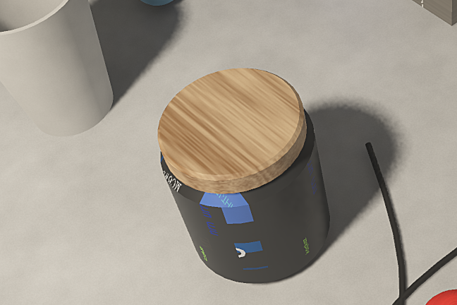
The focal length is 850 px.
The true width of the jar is 8.1cm.
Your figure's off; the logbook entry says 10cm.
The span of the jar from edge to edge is 10cm.
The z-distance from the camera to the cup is 65cm.
